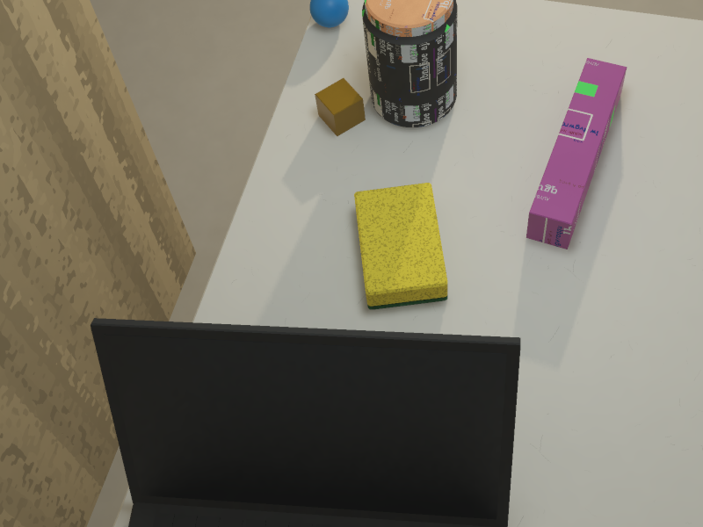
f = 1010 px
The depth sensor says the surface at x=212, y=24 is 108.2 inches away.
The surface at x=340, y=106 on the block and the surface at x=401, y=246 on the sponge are 8.6 inches apart.
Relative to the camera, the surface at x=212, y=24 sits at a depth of 108.2 inches.
